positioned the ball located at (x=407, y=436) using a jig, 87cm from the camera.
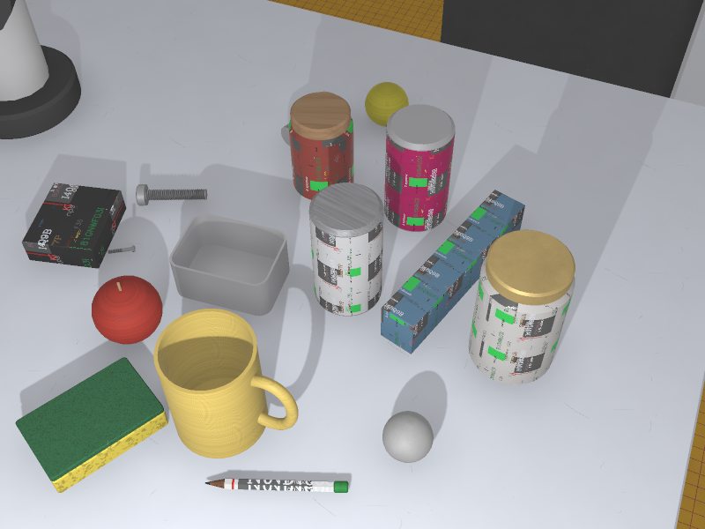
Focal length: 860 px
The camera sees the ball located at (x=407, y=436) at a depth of 87cm.
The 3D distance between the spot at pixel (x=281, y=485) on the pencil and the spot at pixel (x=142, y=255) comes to 37cm.
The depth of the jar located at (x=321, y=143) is 107cm.
